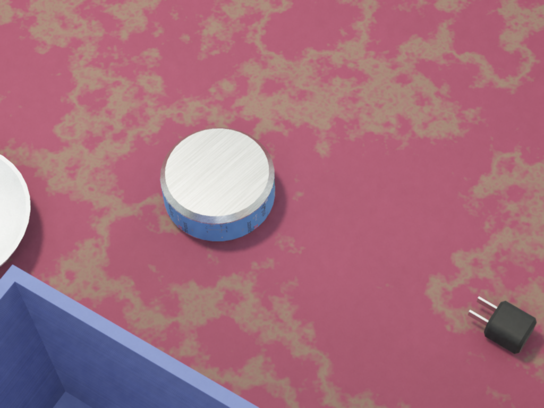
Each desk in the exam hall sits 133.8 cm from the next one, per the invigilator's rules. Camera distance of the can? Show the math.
Actual span ≈ 8.3 cm
Opposite edges: (161, 184), (274, 184)
Span in the image = 274 − 161 = 113 px
Focal length ≈ 1120 px
Distance from the camera = focal length × actual span ÷ span in the image = 1120 × 8.3 ÷ 113 = 82.3 cm
